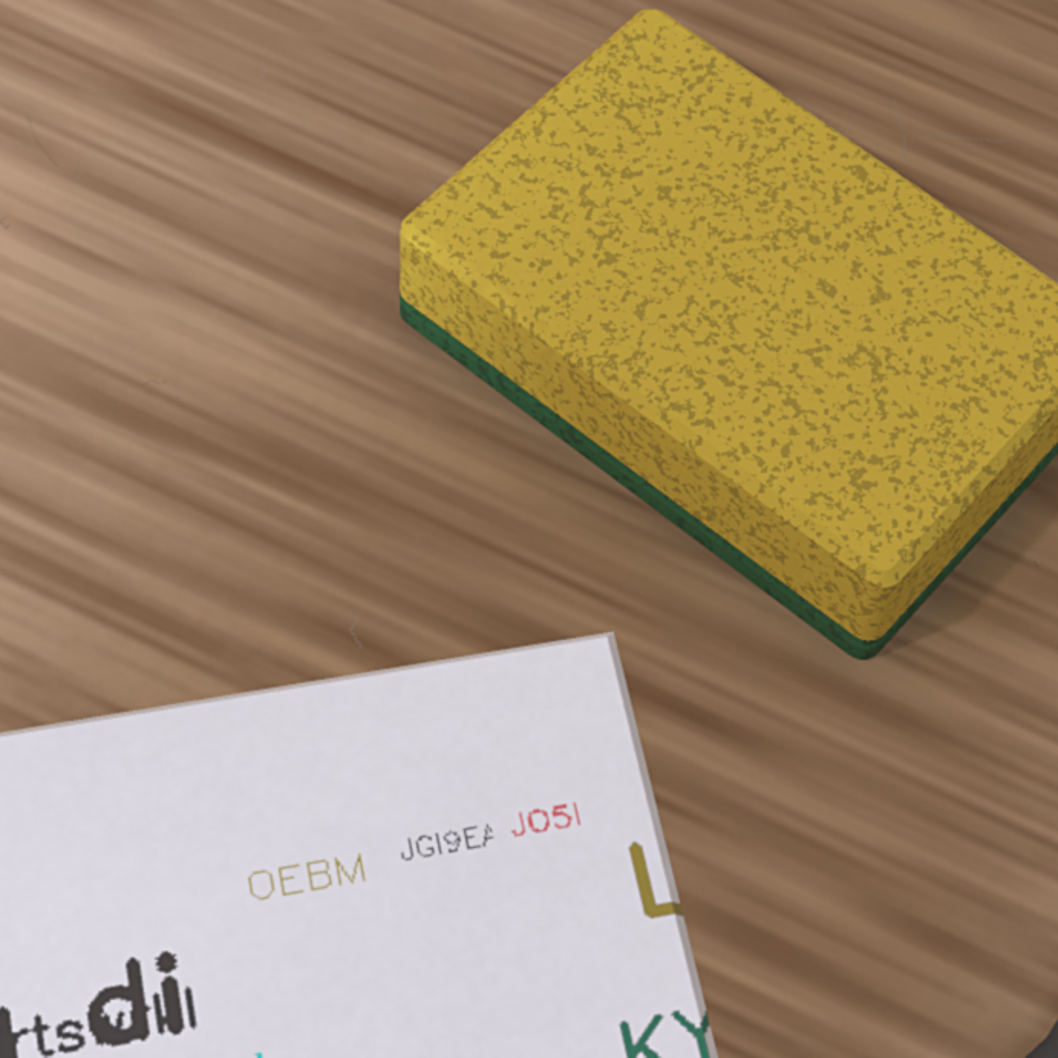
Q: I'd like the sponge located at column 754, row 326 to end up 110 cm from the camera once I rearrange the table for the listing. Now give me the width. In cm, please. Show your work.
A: Distance from the camera: about 52.4 cm
Opposite edges: (622, 485), (869, 155)
Span in the image = sqrt((869 - 622)^2 + (485 - 155)^2) = 412 px
Focal length: about 2990 px
Physical span = distance from the camera * span in the image / focal length = 52.4 * 412 / 2990 = 7.2 cm
